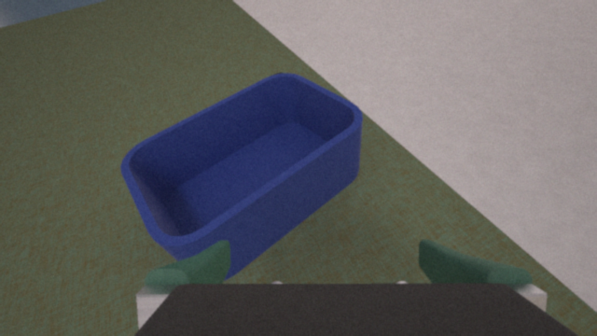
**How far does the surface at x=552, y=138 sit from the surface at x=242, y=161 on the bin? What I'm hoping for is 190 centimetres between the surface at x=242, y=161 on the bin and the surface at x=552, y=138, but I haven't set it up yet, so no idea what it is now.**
158 centimetres

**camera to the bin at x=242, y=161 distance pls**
30 centimetres

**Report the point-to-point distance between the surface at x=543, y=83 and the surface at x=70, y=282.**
214 centimetres

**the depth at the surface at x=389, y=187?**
25 centimetres

